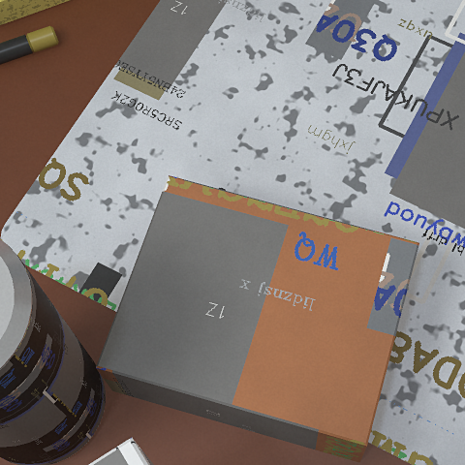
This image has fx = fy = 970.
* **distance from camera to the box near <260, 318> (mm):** 377
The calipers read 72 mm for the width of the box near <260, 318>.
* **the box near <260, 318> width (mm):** 72
